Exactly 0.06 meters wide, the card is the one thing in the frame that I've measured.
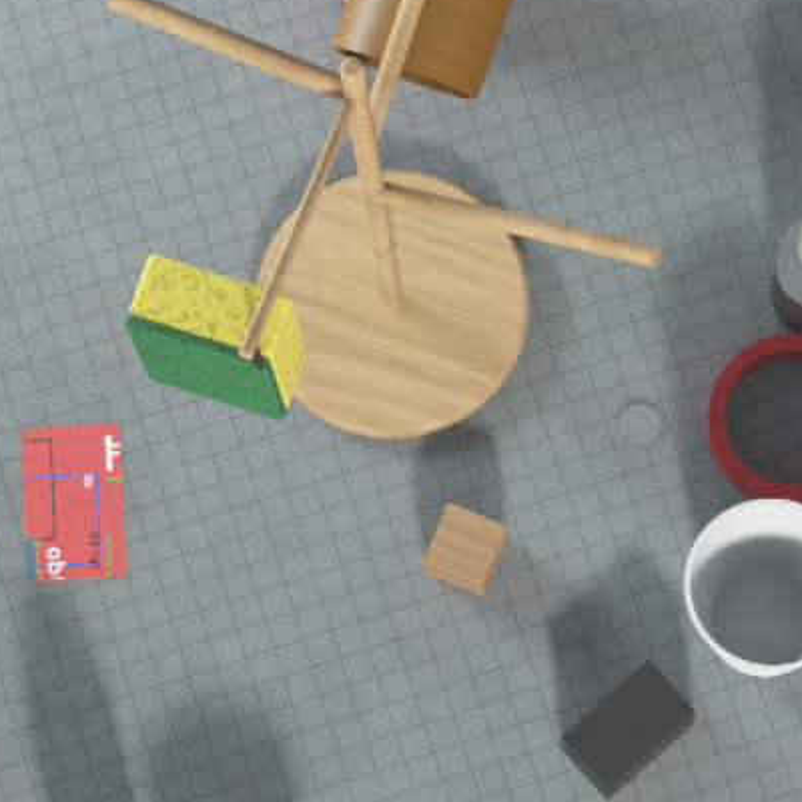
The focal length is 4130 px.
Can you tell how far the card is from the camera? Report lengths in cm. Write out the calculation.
Actual span = 6.0 cm (from the question)
Endpoints: (24, 505), (120, 500)
Span in the image = sqrt((120 - 24)**2 + (505 - 500)**2) = 96 px
Distance from the camera = focal length * actual span / span in the image = 4130 * 6.0 / 96 = 258.1 cm
